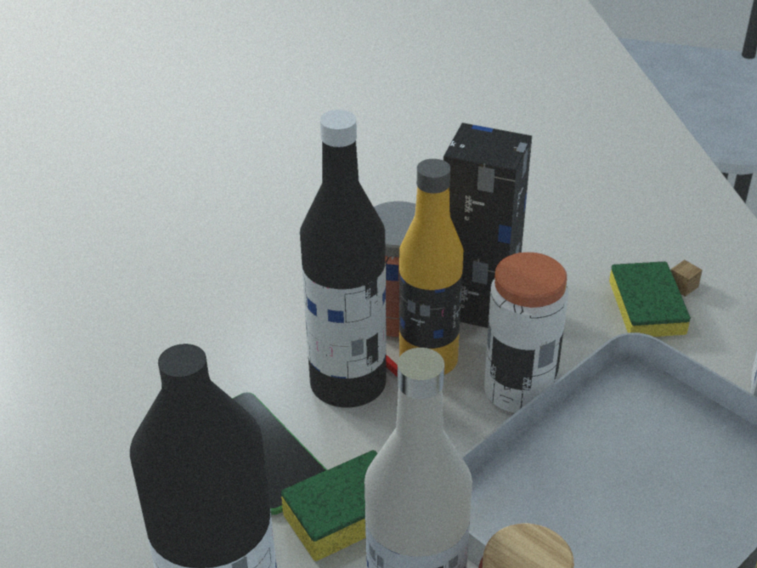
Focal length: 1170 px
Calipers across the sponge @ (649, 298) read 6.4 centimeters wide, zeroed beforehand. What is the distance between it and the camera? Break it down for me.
Actual span = 6.4 cm (from the question)
Edges: (619, 310), (678, 289)
Span in pixels = √((678 - 619)² + (310 - 289)²) = 63 px
Distance from the camera = focal length × actual span / span in pixels = 1170 × 6.4 / 63 = 118.9 cm
